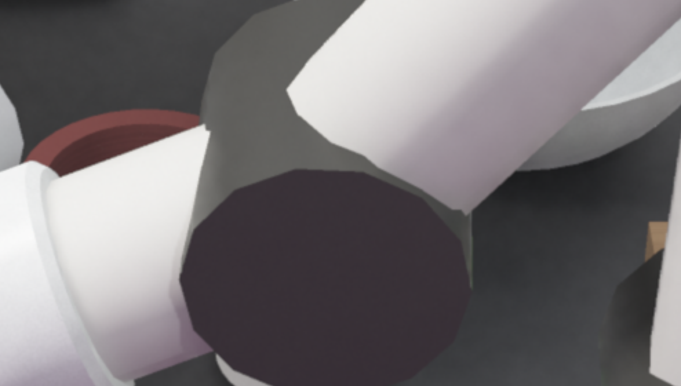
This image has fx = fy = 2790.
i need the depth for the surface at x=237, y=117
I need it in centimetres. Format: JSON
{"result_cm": 72.5}
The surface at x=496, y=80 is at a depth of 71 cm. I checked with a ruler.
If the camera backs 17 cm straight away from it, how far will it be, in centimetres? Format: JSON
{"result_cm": 88}
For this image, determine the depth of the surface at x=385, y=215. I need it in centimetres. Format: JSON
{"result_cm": 74.3}
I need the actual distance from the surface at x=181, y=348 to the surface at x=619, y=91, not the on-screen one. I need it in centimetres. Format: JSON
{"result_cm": 48.7}
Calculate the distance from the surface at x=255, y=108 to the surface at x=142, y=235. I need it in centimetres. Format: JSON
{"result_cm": 4.7}
